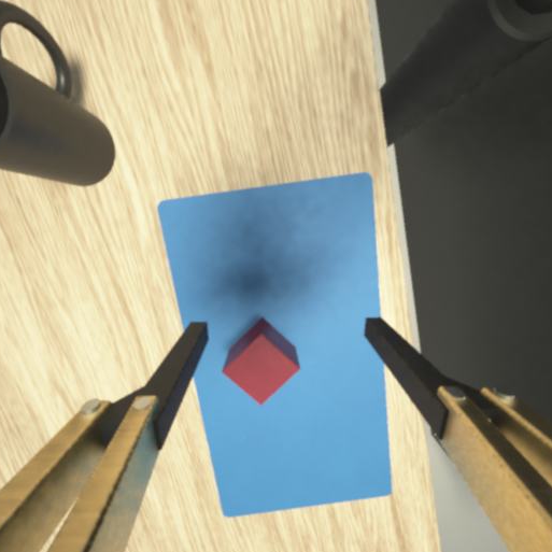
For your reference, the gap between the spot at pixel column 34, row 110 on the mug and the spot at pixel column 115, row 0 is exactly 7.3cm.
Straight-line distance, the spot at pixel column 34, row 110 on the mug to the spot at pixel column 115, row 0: 7.3cm.
